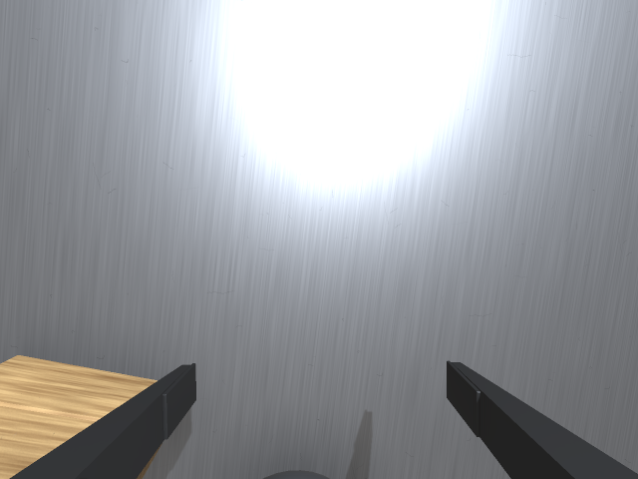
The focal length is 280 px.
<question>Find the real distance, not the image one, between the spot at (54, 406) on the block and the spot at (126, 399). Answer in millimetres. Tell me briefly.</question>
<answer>Approximately 30 millimeters.</answer>
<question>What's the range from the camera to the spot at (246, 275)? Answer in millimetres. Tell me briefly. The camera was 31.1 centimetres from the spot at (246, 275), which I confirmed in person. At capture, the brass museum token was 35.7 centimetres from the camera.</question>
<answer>311 millimeters from the camera.</answer>
